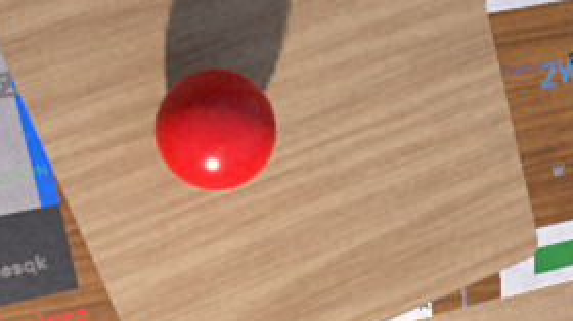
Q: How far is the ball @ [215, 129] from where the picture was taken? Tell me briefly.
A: I'd estimate 39.7 cm.
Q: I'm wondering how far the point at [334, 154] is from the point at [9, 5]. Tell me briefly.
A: Approximately 20.6 cm.
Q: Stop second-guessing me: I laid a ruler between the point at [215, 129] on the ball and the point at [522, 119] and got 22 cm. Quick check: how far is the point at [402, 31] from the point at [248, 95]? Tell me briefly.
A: I get 12 cm.
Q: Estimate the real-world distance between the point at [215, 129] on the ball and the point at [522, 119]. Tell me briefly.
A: 22 cm
